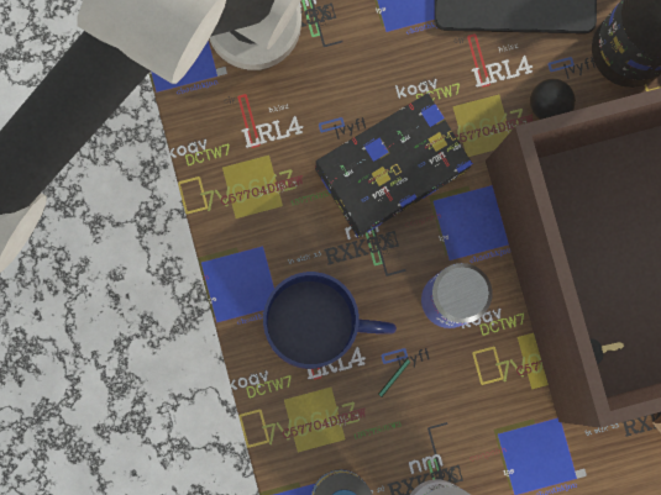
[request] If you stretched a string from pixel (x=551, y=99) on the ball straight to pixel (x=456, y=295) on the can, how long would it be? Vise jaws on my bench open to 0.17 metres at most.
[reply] 0.234 metres
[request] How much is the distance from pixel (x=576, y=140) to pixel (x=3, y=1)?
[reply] 1.022 metres
